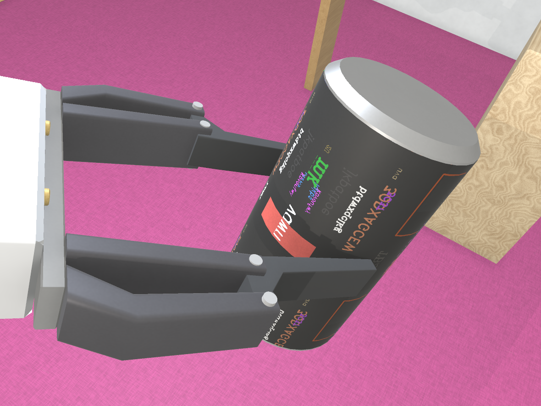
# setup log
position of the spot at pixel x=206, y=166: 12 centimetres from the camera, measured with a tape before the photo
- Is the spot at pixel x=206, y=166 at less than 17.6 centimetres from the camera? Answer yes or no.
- yes
